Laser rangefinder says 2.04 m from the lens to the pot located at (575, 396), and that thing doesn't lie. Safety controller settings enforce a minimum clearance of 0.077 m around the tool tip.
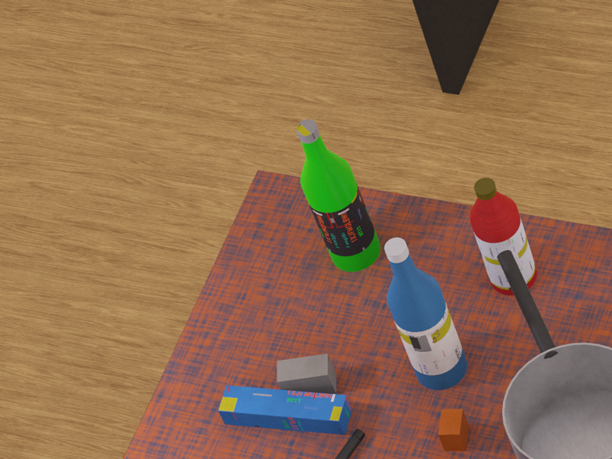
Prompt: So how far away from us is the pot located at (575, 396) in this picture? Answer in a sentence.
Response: Relative to the camera, the pot located at (575, 396) sits at a depth of 2.04 m.

